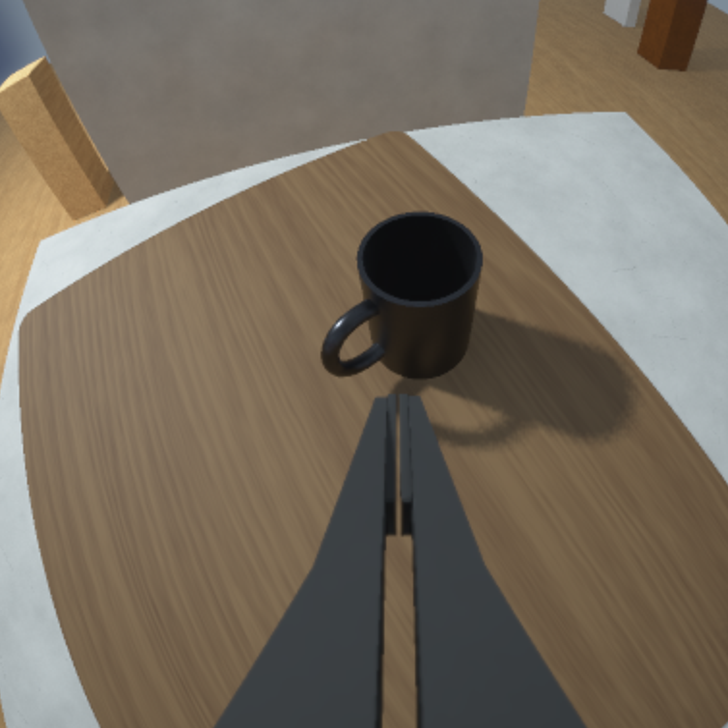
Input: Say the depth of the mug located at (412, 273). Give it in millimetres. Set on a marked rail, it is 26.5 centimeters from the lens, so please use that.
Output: 265 millimeters.
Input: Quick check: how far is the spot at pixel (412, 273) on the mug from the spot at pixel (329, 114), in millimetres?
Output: Around 466 millimeters.
